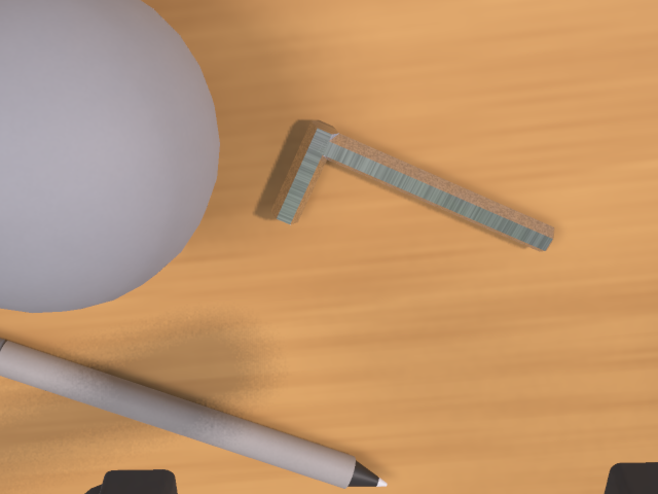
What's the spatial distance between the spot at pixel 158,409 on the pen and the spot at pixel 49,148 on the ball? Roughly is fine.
10 cm
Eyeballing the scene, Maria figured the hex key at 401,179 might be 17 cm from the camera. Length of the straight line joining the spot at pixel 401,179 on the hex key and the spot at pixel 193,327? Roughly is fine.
7 cm
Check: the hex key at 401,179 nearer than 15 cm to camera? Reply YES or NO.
NO
